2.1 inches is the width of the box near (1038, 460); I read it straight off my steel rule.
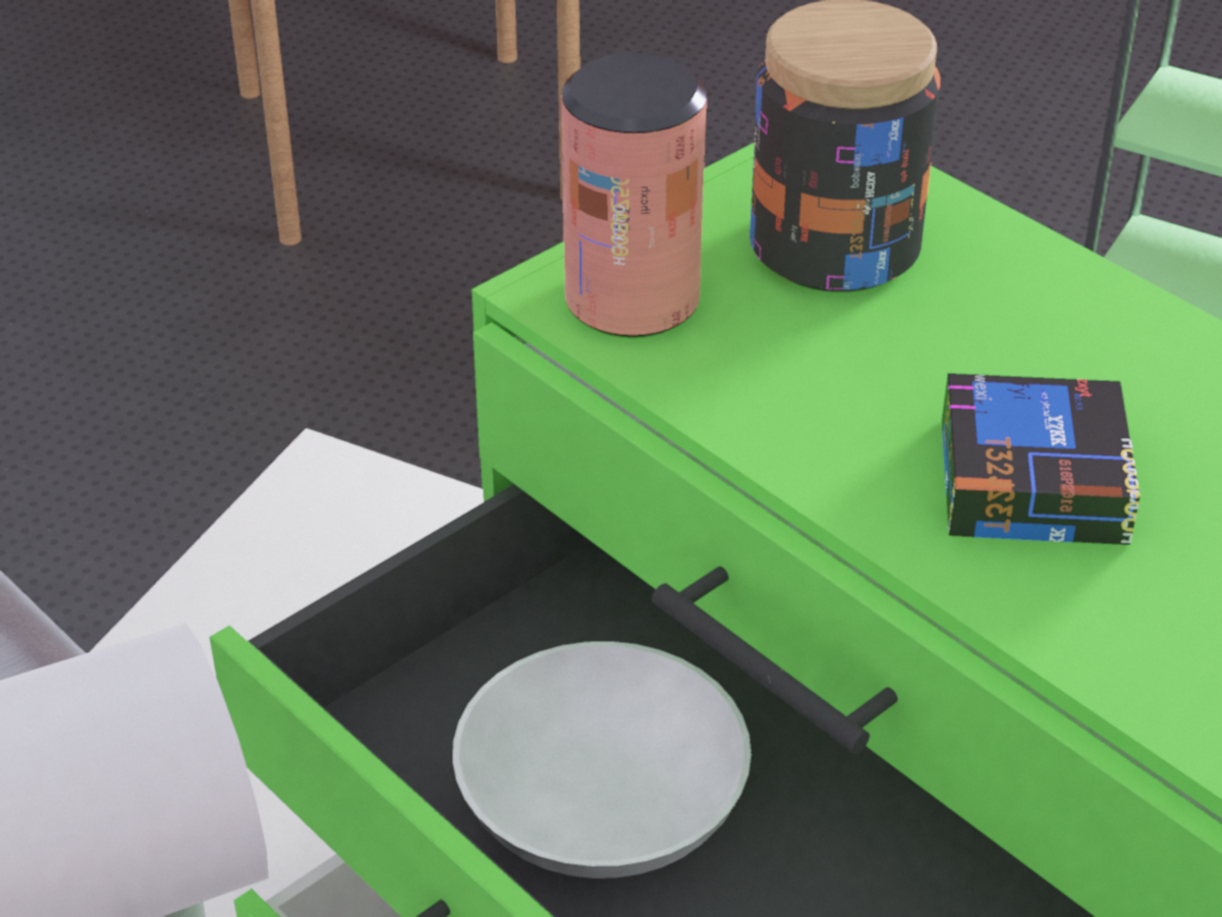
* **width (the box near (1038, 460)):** 2.1 inches
